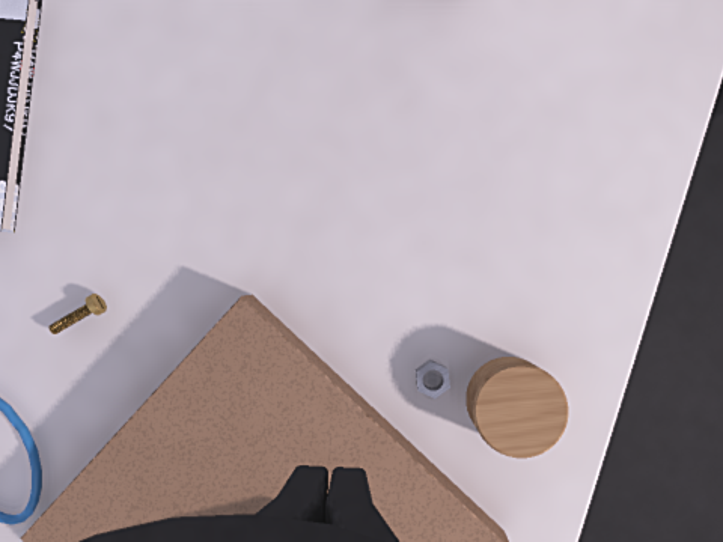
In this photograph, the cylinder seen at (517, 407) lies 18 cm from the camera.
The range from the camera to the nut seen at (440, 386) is 19.6 cm.
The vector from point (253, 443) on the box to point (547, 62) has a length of 17.5 cm.
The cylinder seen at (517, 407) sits 18 cm from the camera.
